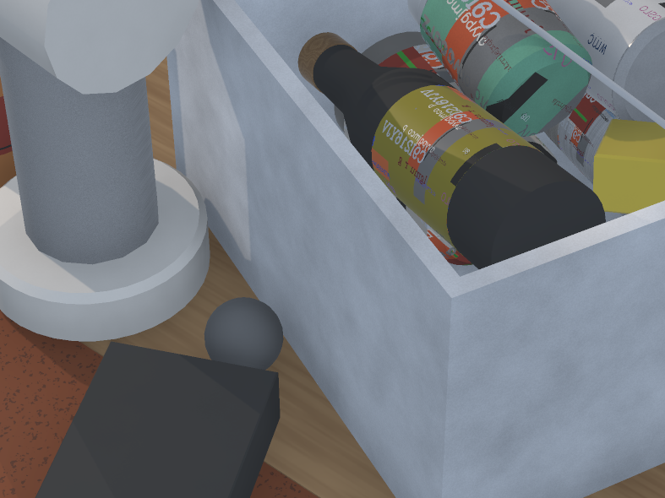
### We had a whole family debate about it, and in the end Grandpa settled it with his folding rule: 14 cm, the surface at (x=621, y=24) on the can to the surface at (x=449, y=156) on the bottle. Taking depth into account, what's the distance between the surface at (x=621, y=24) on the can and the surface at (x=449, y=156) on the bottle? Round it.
14 cm.

